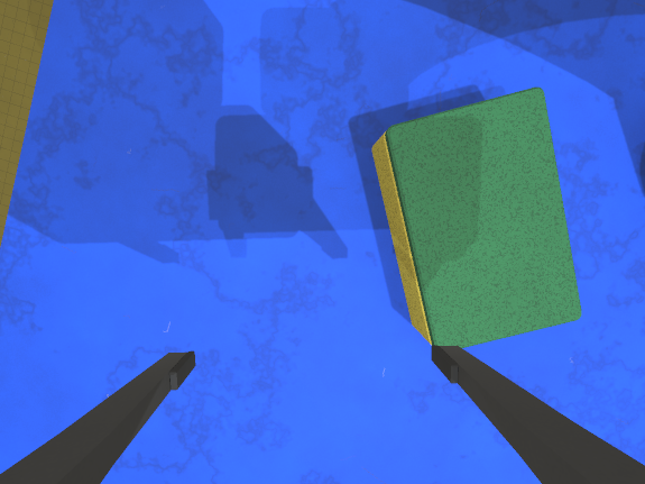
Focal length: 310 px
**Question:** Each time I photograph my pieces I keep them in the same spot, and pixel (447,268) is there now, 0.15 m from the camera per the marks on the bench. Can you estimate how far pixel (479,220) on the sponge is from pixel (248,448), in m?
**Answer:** 0.194 m.

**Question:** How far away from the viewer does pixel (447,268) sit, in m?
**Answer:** 0.15 m.

